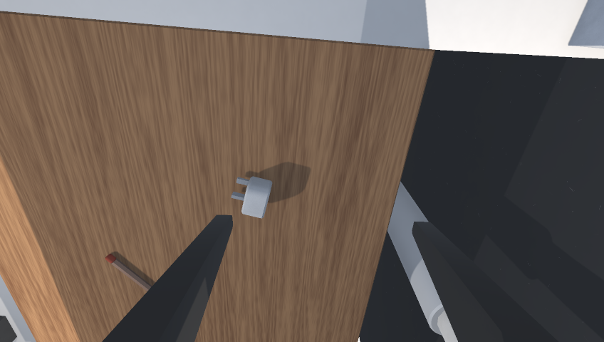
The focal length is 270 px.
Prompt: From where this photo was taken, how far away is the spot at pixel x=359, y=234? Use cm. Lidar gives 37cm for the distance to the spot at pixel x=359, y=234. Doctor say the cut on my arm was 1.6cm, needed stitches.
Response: 37cm

